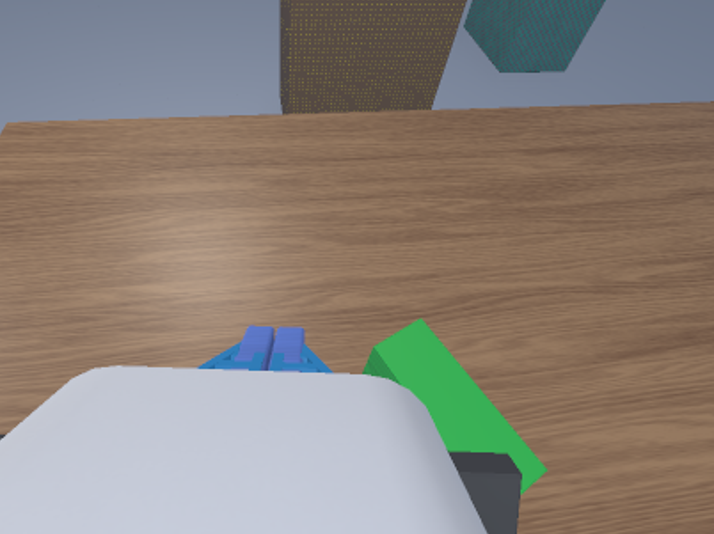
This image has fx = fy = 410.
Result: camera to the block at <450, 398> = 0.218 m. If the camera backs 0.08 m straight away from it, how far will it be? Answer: 0.298 m
